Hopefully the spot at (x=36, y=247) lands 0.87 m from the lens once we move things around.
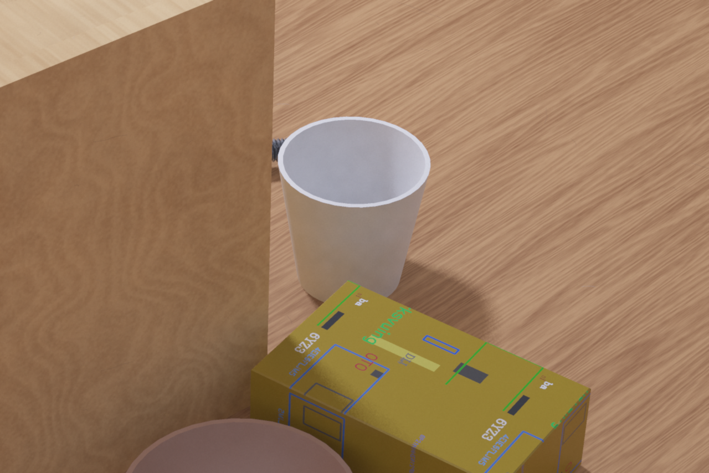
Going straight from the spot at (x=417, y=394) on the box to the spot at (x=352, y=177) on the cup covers 0.21 m.
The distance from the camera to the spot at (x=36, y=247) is 1.22 m.
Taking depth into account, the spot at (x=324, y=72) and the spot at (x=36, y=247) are 0.49 m apart.
